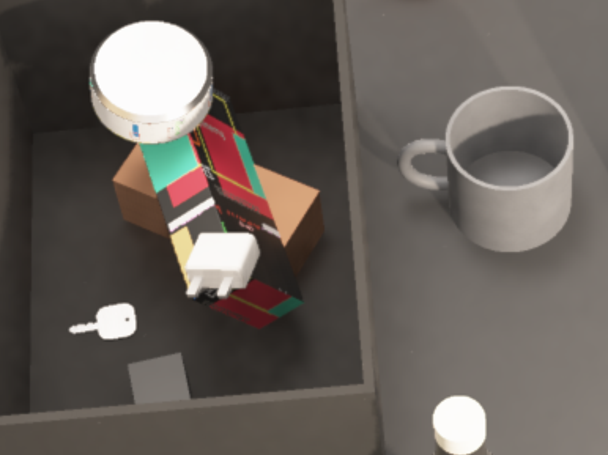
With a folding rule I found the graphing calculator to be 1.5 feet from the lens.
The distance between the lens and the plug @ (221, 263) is 5 feet.
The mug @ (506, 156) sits 6 feet from the camera.
